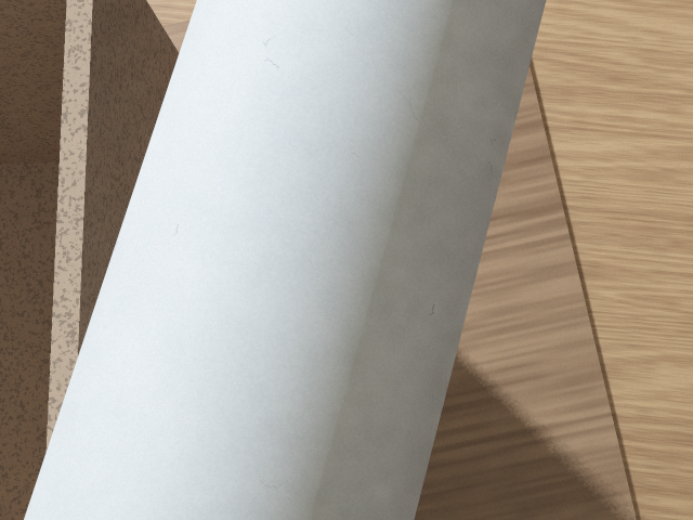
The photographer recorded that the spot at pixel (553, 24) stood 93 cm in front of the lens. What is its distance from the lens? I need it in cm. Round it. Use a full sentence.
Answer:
The camera depth at the spot at pixel (553, 24) is 93 cm.
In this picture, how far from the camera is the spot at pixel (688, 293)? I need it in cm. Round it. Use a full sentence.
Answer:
Seen from the camera, the spot at pixel (688, 293) lies at a depth of 89 cm.
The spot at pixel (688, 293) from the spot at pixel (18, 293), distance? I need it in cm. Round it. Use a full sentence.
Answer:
Measured in 3D, the distance from the spot at pixel (688, 293) to the spot at pixel (18, 293) is 33 cm.
